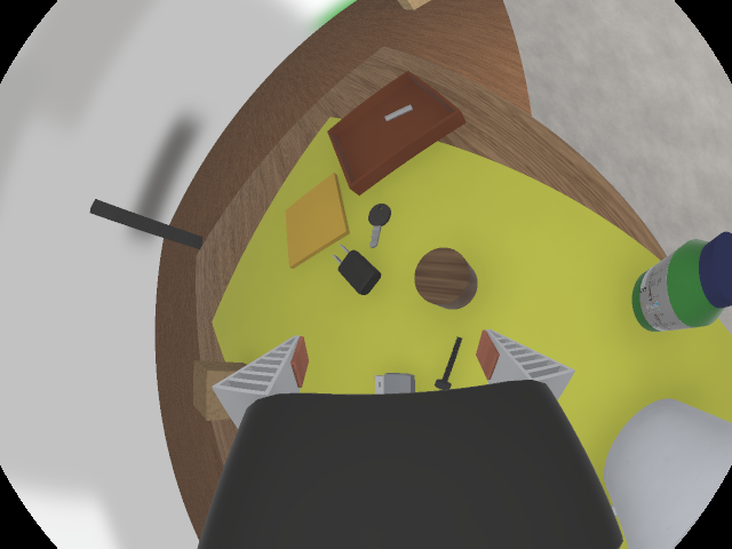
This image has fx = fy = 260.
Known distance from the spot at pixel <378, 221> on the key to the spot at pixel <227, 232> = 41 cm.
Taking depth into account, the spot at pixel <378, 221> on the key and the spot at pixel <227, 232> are 41 cm apart.
